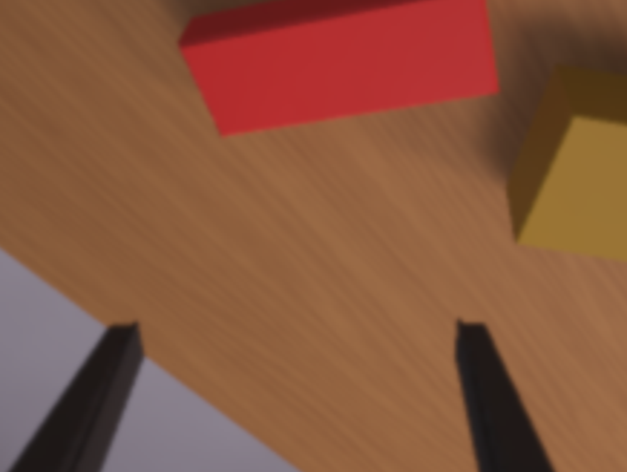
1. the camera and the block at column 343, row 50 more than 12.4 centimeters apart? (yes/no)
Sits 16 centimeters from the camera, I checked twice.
Yes.
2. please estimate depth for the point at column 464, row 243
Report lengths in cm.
23.4 centimeters.
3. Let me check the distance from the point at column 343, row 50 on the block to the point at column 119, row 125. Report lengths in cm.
9.1 centimeters.
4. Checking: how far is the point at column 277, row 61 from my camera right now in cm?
16.5 centimeters.
